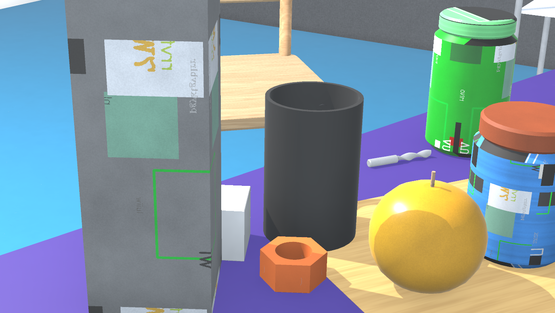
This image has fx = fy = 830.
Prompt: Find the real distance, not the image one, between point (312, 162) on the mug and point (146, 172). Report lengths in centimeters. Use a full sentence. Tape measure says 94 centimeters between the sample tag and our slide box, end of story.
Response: A string stretched from point (312, 162) on the mug to point (146, 172) would measure 13.2 centimeters.

